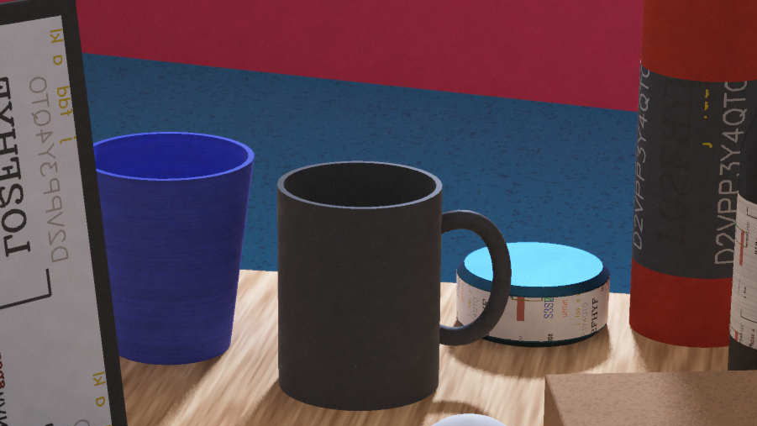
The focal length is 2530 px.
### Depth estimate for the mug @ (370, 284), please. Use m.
1.26 meters

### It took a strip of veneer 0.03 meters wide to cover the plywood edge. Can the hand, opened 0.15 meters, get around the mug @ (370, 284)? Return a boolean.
true

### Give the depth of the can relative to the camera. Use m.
1.37 meters

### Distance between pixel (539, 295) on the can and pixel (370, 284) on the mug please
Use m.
0.13 meters

